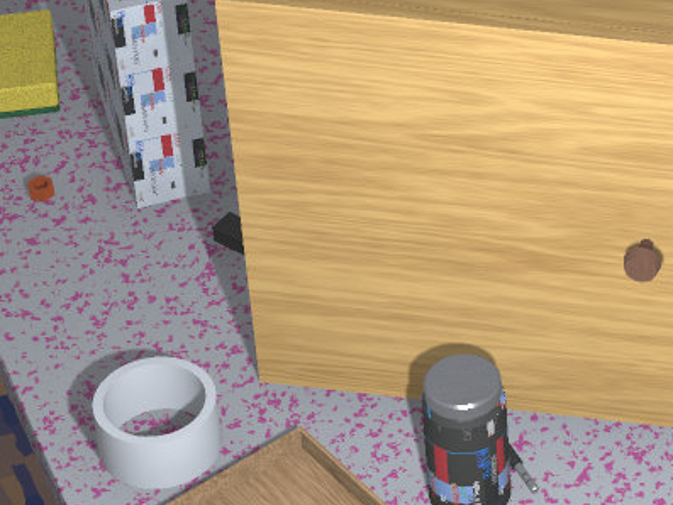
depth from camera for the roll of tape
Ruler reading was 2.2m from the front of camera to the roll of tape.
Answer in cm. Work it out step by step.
Depth = 220.0 cm (your figure)
So the depth is 220.0 cm.
